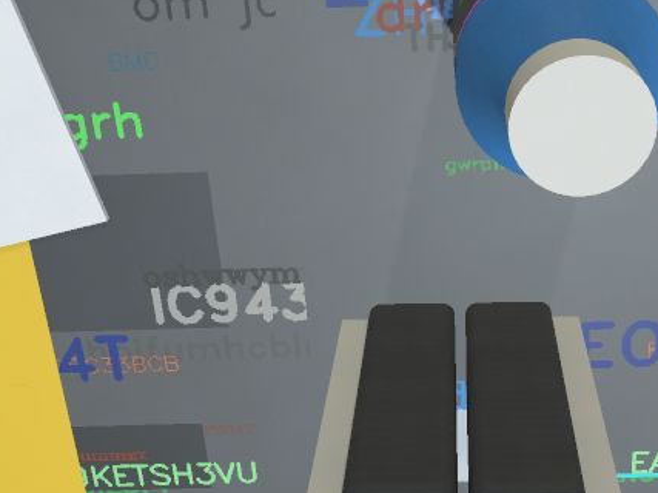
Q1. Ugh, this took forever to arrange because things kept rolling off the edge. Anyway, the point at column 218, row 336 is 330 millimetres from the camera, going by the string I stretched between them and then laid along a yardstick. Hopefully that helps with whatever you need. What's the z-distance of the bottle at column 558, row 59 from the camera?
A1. That's 179 millimetres.

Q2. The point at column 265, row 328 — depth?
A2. 327 millimetres.

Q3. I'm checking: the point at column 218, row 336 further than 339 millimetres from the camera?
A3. no

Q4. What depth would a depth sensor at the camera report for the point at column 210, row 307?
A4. 325 millimetres from the camera.

